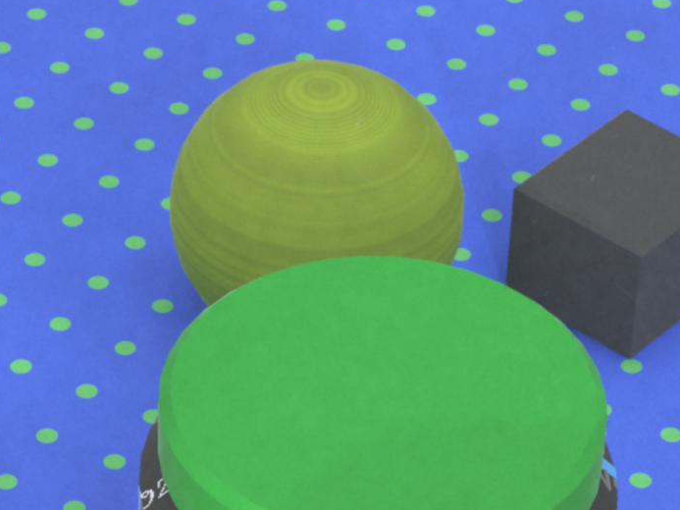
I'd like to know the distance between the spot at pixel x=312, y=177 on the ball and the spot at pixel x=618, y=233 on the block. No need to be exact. roughly 8cm
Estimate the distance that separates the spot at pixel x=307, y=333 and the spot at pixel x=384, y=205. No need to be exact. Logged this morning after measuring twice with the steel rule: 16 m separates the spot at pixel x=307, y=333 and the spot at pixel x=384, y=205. It looks closer to 16cm, so I'd double-check that 16 m.
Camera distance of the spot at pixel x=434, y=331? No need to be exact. roughly 60cm
